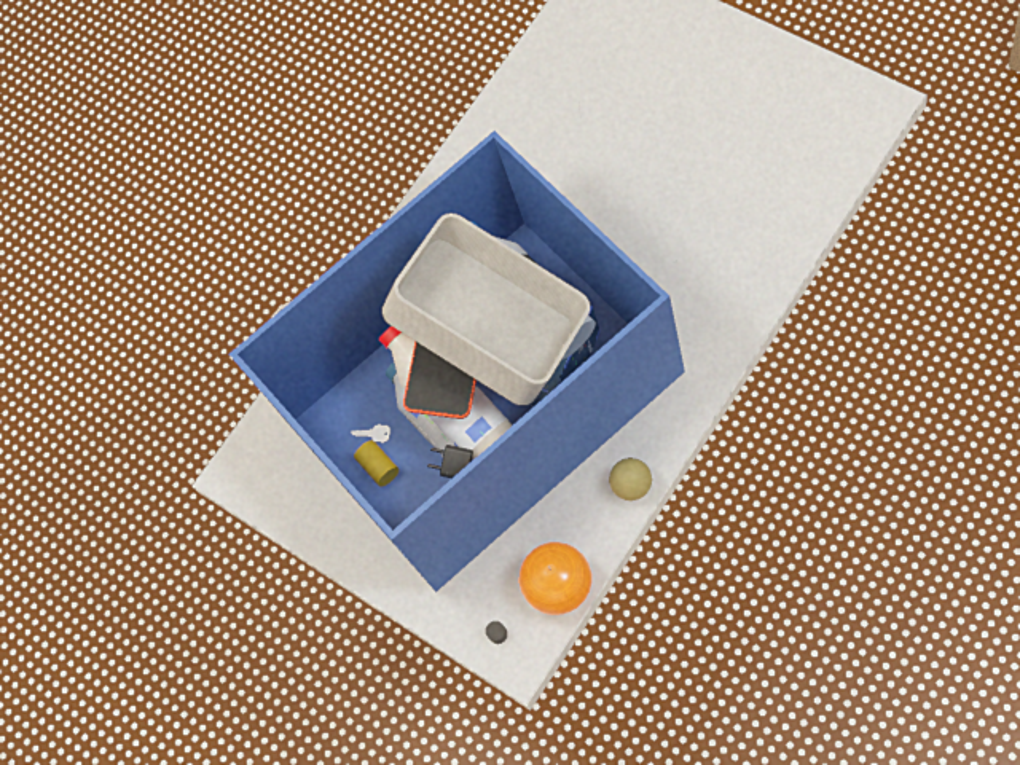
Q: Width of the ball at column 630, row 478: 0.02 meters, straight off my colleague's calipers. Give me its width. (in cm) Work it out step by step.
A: Real size = 2.0 cm (given)
No estimate is needed, so the answer is 2.0 cm.
